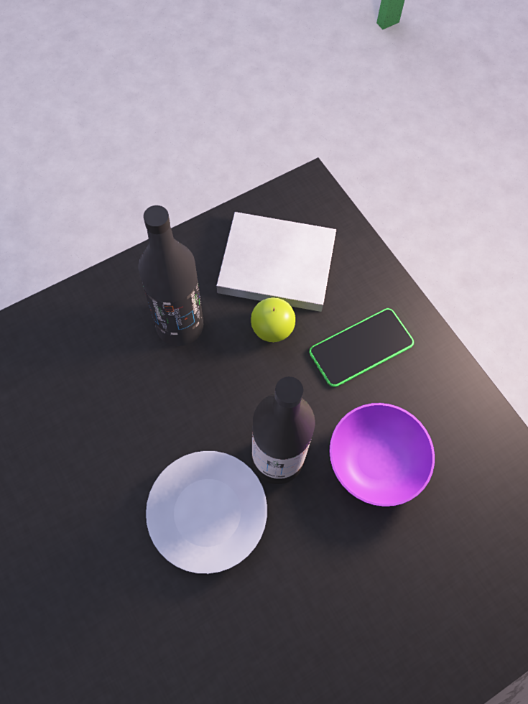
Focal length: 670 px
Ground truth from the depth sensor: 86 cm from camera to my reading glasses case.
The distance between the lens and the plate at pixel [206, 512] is 95 cm.
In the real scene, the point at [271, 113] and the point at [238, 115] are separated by 11.2 cm, point to point.
